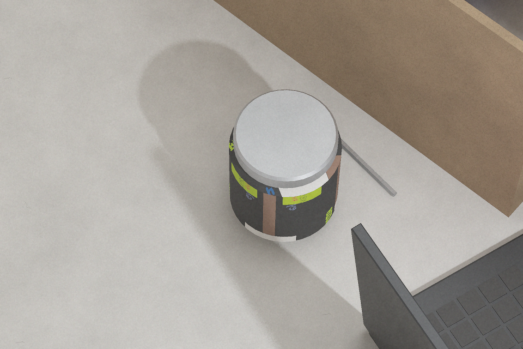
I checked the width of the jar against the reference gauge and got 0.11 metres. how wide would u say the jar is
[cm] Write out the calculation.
Physical size = 11.0 cm (from the question)
No estimate is needed, so the answer is 11.0 cm.
